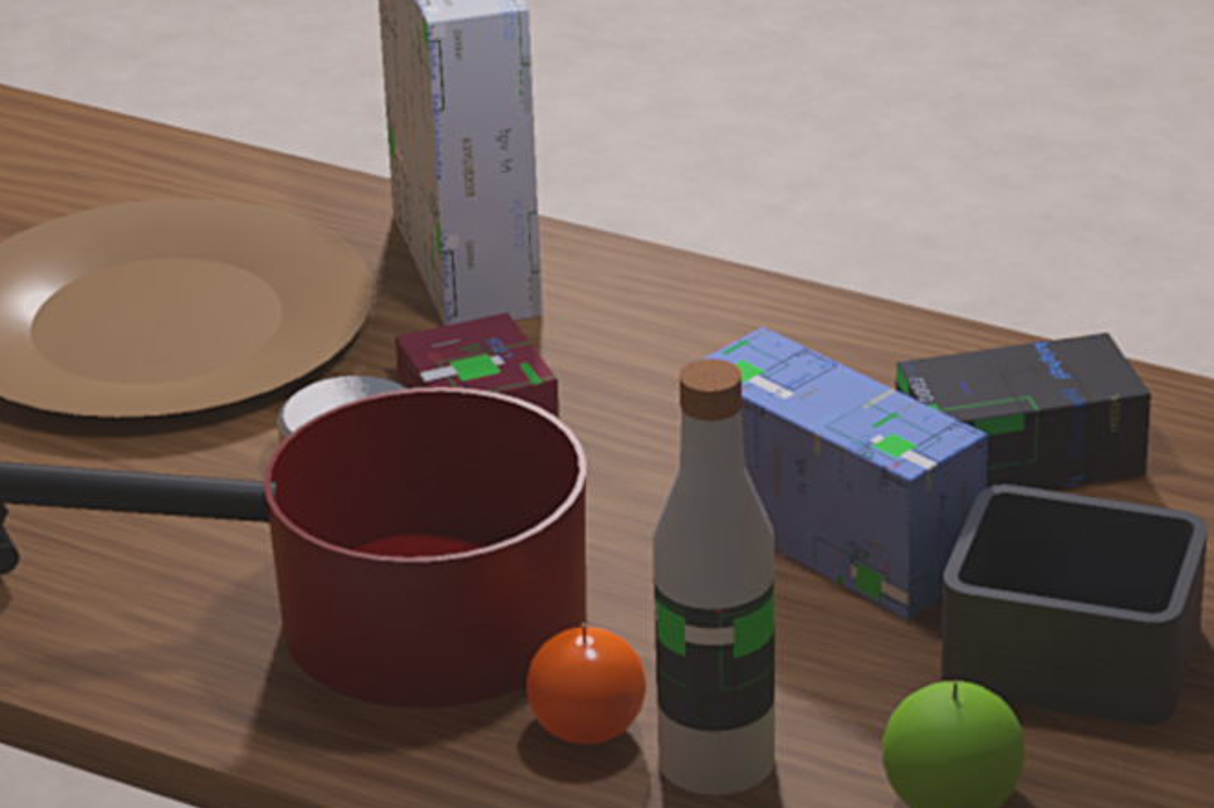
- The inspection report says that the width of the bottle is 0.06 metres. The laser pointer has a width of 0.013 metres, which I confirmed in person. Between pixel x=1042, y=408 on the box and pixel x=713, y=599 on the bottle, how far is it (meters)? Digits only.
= 0.35
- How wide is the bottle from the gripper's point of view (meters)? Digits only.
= 0.06
